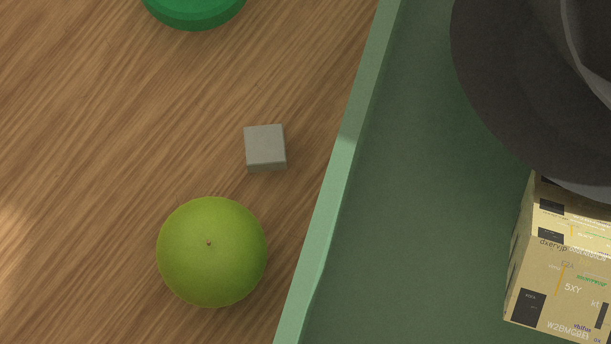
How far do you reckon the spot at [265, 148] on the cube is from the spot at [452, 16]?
157 millimeters

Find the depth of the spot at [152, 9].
1199 millimeters

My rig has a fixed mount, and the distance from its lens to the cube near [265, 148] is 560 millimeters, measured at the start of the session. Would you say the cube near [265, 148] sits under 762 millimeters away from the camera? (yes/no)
yes

